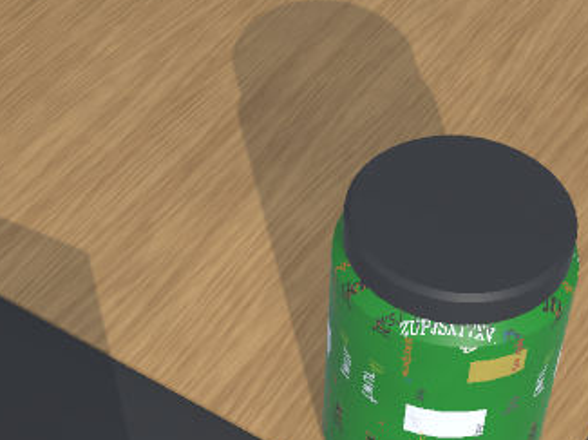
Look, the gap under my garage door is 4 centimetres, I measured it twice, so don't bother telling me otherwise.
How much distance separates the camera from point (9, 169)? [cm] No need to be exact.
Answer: Approximately 68 centimetres.
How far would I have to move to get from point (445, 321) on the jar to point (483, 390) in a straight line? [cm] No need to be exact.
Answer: approx 4 centimetres
